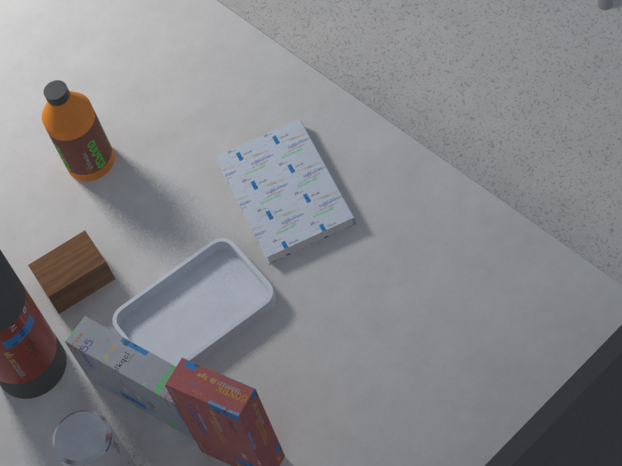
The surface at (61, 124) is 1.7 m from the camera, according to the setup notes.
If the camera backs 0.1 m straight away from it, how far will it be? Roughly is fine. 1.8 m.
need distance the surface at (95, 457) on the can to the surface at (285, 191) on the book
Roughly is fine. 0.4 m.
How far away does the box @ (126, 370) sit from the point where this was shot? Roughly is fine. 1.5 m.
